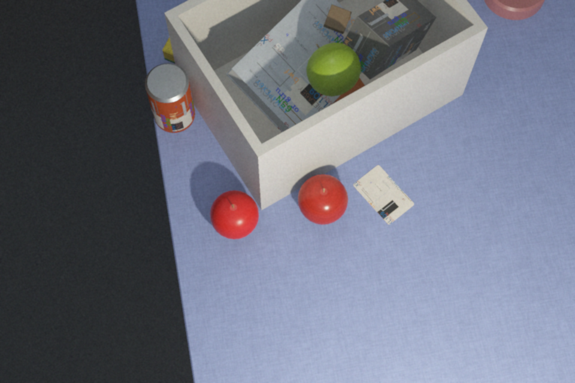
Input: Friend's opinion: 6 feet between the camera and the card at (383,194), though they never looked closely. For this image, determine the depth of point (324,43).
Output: 5 feet.
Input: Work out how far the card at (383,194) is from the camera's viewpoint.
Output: 5 feet.
